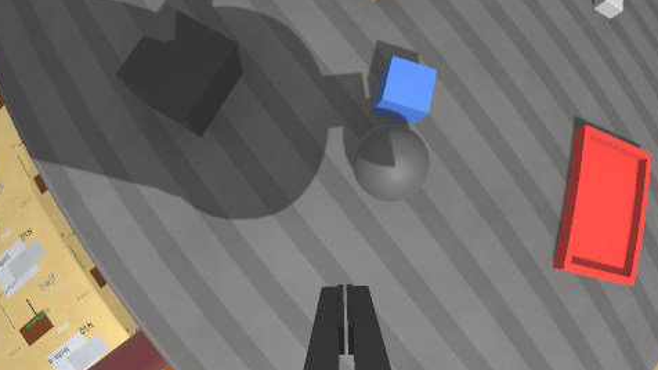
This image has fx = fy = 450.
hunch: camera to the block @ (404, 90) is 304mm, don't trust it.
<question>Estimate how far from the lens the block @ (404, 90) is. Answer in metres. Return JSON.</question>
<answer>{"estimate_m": 0.226}</answer>
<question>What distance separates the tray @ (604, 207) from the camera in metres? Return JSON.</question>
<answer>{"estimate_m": 0.261}</answer>
